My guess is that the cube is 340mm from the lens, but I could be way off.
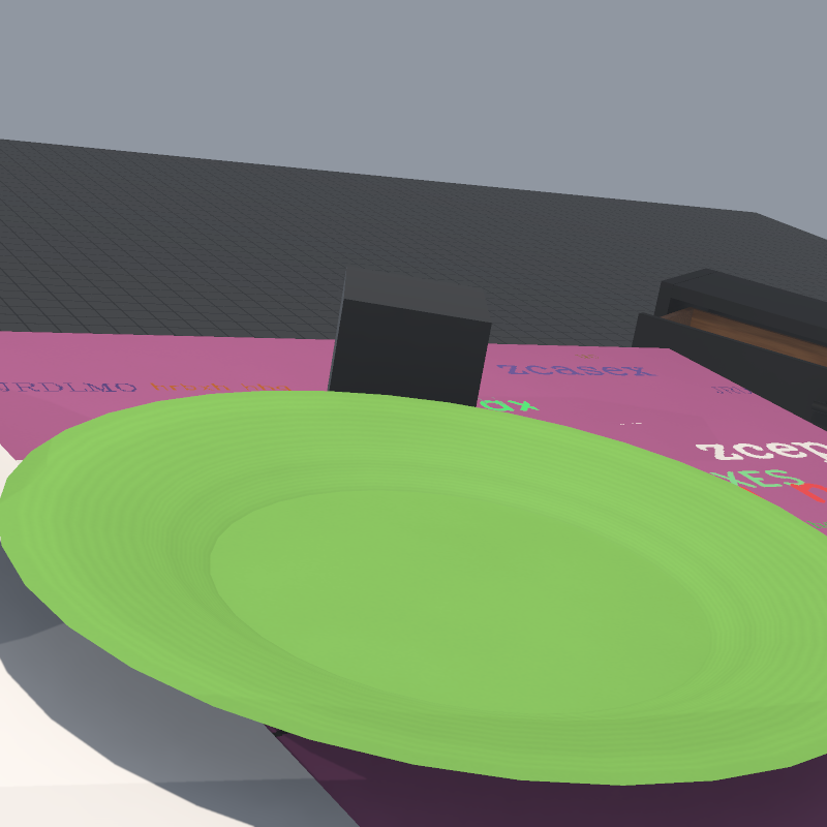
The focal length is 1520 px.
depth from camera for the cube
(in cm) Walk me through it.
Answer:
True span: about 3.6 cm
Endpoints: (337, 328), (486, 351)
Span in pixels = sqrt((486 - 337)^2 + (351 - 328)^2) = 151 px
Distance from the camera = focal length * true span / span in pixels = 1520 * 3.6 / 151 = 36.2 cm
